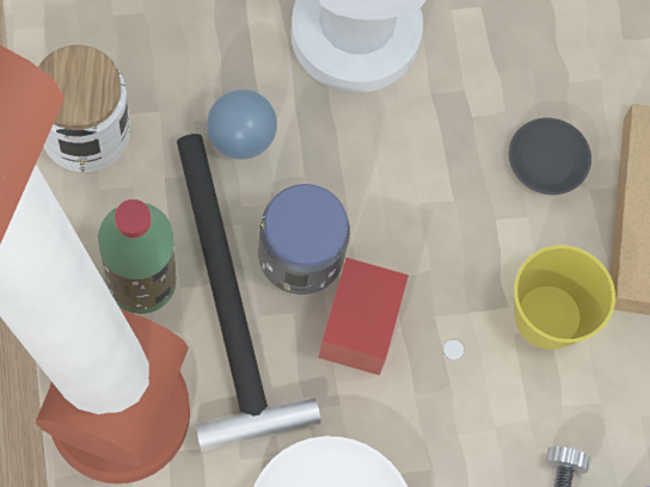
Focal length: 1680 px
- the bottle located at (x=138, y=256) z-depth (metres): 1.42
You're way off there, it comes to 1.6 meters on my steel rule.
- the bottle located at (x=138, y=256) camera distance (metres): 1.6
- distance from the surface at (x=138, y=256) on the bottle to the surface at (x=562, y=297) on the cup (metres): 0.47
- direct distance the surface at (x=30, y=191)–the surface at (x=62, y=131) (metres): 0.58
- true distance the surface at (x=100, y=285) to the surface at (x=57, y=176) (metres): 0.47
